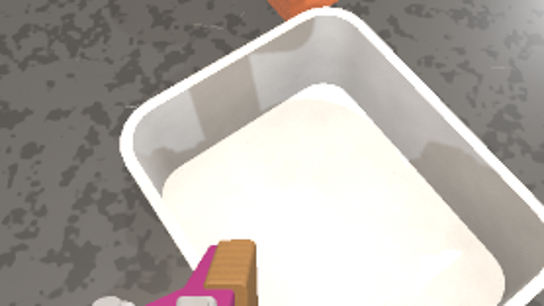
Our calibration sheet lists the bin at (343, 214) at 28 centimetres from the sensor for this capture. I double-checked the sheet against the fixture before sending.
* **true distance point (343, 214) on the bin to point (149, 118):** 10 centimetres
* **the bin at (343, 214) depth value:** 28 centimetres
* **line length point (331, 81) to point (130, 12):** 12 centimetres
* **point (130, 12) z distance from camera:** 34 centimetres
